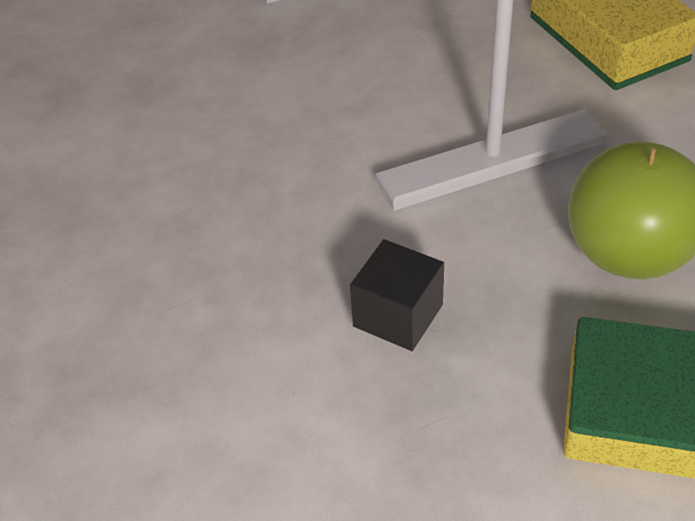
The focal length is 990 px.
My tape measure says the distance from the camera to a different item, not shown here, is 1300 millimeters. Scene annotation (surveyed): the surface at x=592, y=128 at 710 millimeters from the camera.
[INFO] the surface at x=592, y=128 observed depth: 710 millimeters
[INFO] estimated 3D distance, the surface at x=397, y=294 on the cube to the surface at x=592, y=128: 228 millimeters
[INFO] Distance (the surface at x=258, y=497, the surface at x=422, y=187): 246 millimeters
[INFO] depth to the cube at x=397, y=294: 578 millimeters
